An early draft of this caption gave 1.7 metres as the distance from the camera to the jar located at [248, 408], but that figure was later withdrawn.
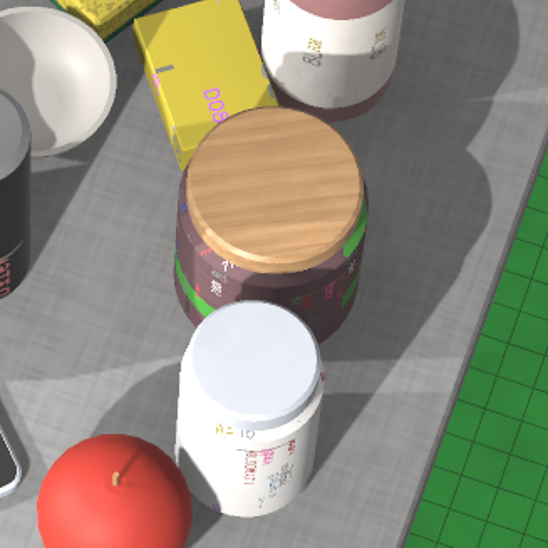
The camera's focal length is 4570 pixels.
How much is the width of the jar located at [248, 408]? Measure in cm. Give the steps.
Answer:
Depth: about 205.4 cm
Edge pixels: (180, 399), (318, 417)
Size in pixels = sqrt((318 - 180)^2 + (417 - 399)^2) = 139 px
Physical size = depth * size in pixels / focal length = 205.4 * 139 / 4570 = 6.2 cm
